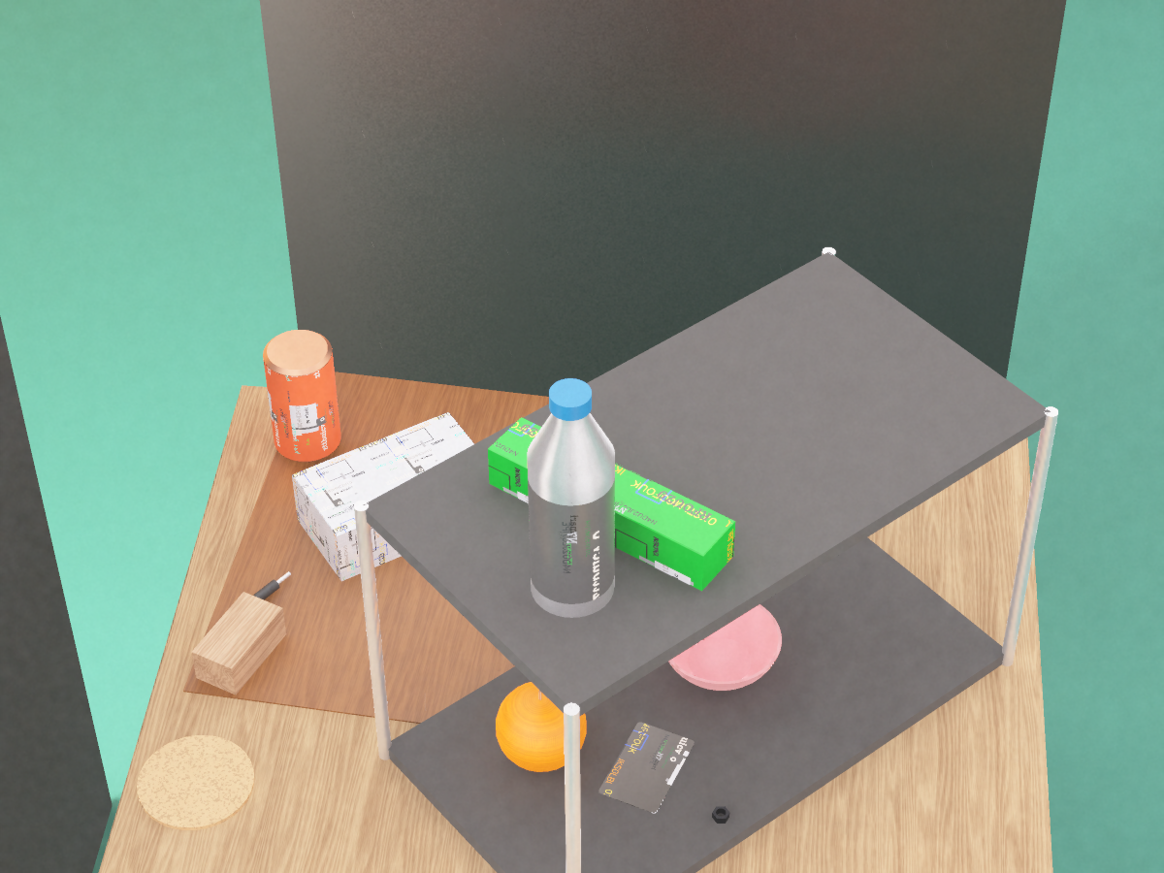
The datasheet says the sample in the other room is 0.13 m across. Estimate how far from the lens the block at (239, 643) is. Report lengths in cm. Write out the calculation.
Physical size ≈ 5.4 cm
Edges: (216, 623), (262, 662)
Size in pixels = √((262 − 216)² + (662 − 623)²) = 60 px
Focal length ≈ 2380 px
Distance = focal length × physical size ÷ size in pixels = 2380 × 5.4 ÷ 60 = 214.2 cm
